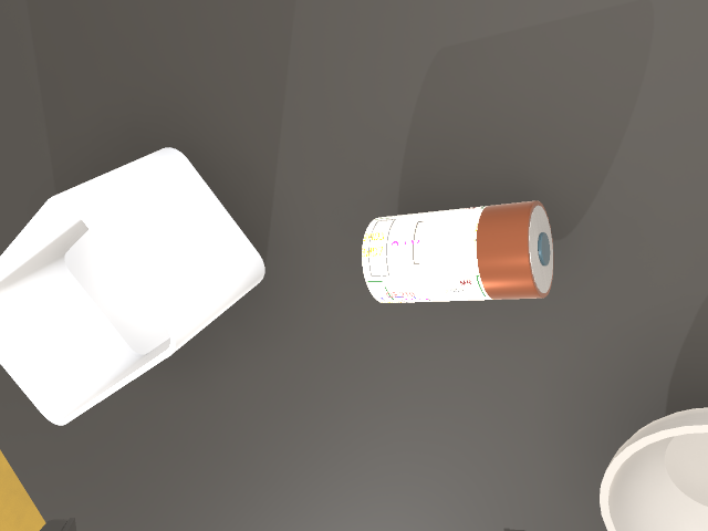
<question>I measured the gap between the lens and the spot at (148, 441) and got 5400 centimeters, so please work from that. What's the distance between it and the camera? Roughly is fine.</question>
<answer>That 5400 centimeters doesn't fit this picture. I'd estimate 41 centimeters.</answer>
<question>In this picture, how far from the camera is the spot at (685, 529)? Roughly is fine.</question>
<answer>approx. 25 centimeters</answer>
